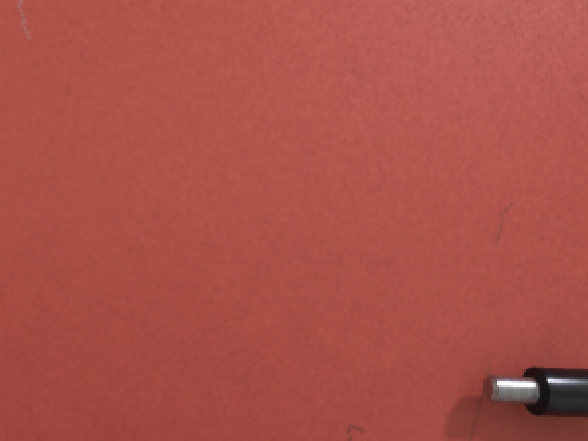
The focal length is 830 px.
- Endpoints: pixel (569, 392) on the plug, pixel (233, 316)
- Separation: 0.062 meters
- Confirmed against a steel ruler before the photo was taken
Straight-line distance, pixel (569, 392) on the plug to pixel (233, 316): 0.062 meters.
